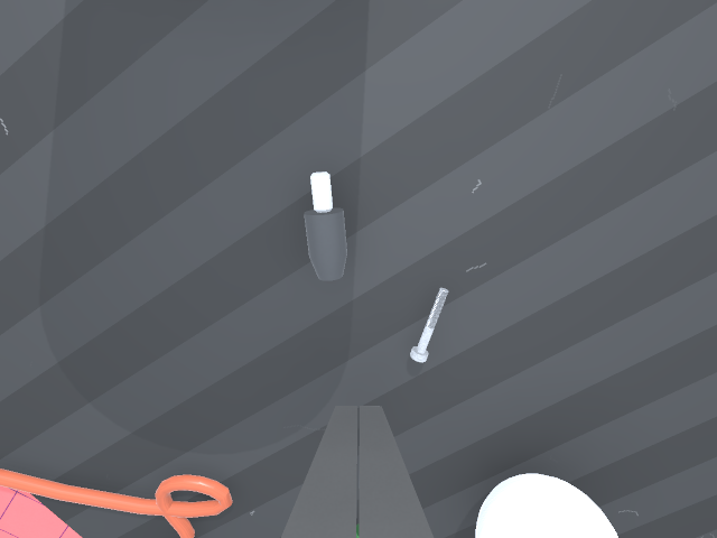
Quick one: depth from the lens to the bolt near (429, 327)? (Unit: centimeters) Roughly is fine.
approx. 13 centimetres
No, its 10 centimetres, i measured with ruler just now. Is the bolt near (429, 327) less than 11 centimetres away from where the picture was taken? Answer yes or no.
yes
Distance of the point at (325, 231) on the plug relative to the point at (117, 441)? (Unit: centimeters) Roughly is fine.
approx. 9 centimetres
